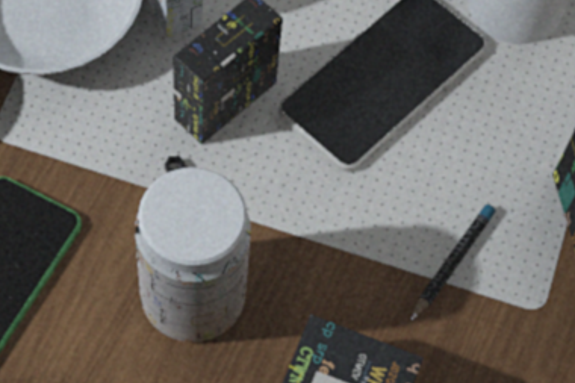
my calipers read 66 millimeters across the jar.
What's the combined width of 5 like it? Going by the figure you gave, it's 330 millimeters.
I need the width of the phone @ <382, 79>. 74 millimeters
